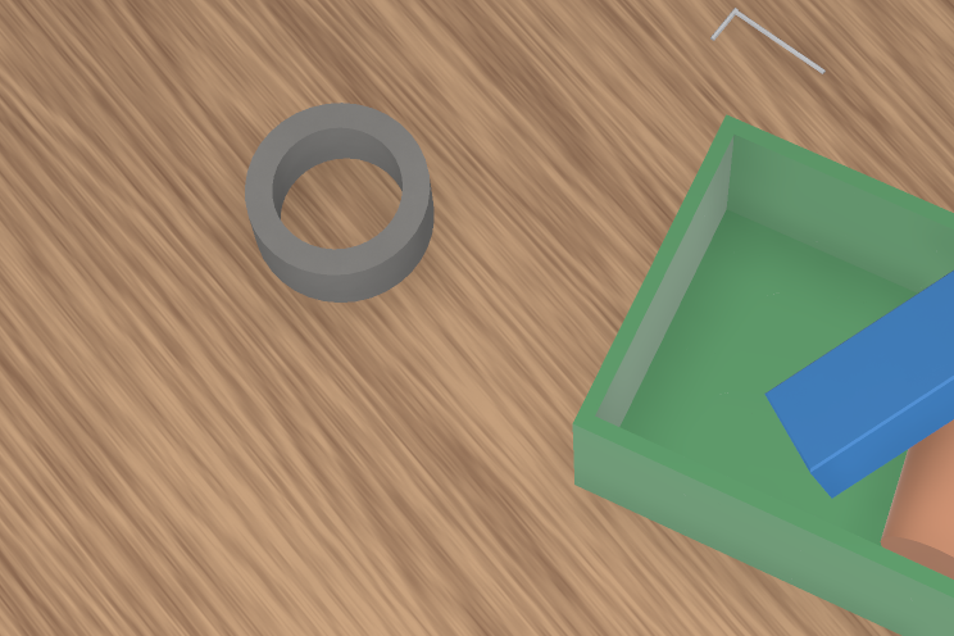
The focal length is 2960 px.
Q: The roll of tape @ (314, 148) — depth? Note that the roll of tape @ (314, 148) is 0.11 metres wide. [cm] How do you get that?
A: Real size ≈ 11.0 cm (as stated)
Opposite edges: (251, 224), (428, 180)
Size in the image = √((428 − 251)² + (224 − 180)²) = 182 px
Depth = focal length × real size ÷ size in the image = 2960 × 11.0 ÷ 182 = 178.9 cm
